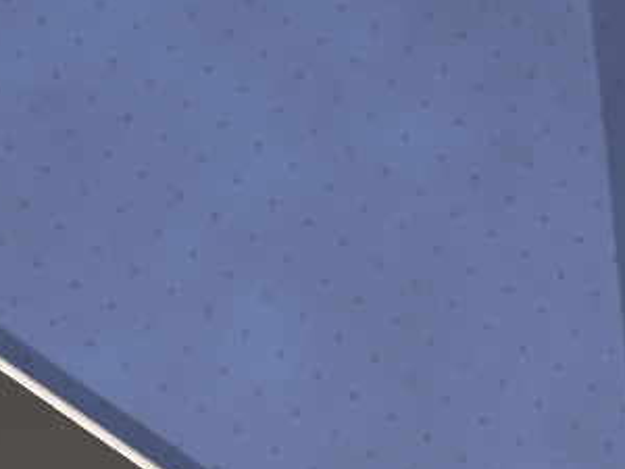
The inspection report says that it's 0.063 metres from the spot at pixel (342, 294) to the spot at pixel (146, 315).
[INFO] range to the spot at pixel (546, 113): 0.375 metres
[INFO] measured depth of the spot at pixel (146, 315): 0.364 metres
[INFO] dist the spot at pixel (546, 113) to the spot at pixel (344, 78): 0.07 metres
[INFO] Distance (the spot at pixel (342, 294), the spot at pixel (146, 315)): 0.063 metres
